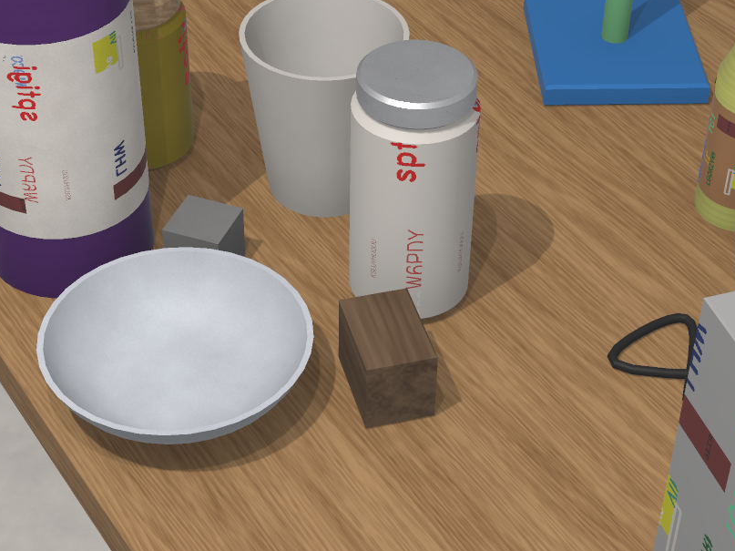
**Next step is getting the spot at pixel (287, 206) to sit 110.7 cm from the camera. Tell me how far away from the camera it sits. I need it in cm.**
91.5

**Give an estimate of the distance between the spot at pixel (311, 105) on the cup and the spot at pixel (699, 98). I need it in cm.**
27.1

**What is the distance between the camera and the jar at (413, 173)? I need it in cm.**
77.9

